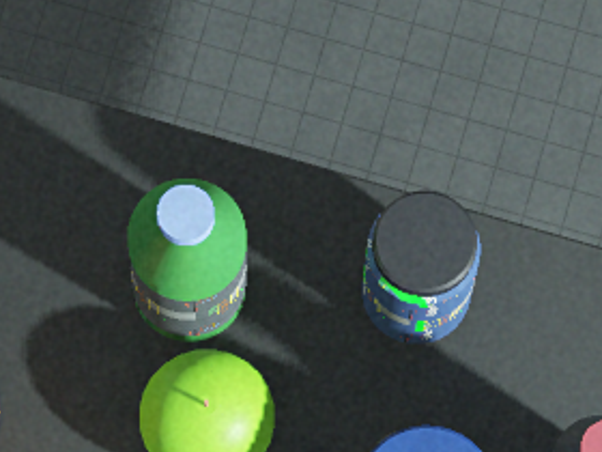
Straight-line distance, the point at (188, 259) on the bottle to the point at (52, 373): 0.17 meters.
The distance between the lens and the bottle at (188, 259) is 2.35 meters.
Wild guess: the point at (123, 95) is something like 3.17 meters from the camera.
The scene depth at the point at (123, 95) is 3.18 meters.
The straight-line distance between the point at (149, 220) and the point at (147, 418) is 0.13 meters.
